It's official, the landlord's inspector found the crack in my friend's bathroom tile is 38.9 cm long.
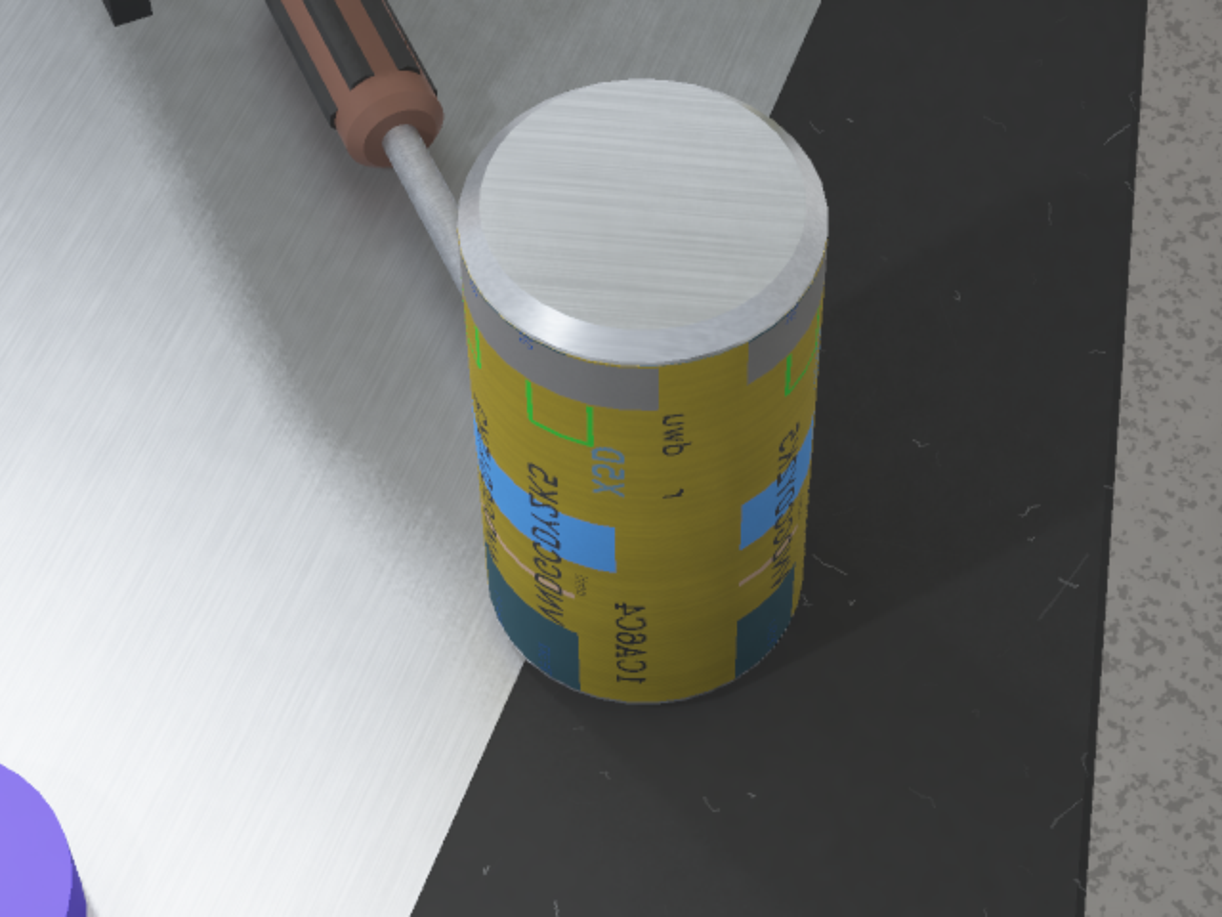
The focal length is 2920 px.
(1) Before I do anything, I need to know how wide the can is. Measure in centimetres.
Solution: 6.4
